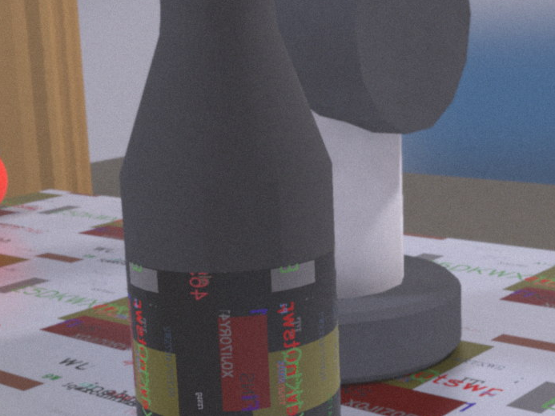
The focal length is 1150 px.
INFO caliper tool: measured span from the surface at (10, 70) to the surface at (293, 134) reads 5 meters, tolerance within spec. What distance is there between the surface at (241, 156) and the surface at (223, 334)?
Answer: Straight line: 0.06 meters.
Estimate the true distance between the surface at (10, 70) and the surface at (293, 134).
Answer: Straight line: 5 meters.
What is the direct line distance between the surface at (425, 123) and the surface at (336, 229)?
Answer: I get 0.085 meters.
